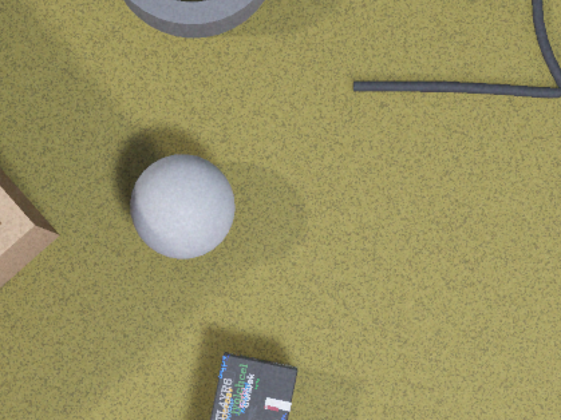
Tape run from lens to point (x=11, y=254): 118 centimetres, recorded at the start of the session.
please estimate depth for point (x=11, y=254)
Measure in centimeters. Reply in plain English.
That's 118 centimetres.
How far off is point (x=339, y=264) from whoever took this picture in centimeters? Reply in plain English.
131 centimetres.
